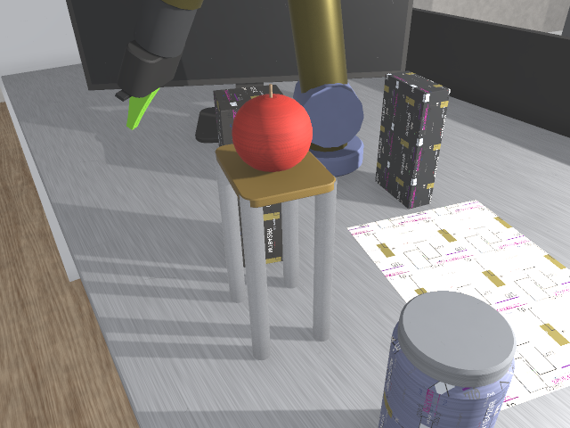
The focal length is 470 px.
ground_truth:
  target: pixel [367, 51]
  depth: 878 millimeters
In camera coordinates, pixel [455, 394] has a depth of 273 millimeters.
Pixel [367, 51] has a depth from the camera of 878 millimeters.
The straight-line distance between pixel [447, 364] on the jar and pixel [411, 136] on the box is 405 millimeters.
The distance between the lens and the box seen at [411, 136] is 619 millimeters.
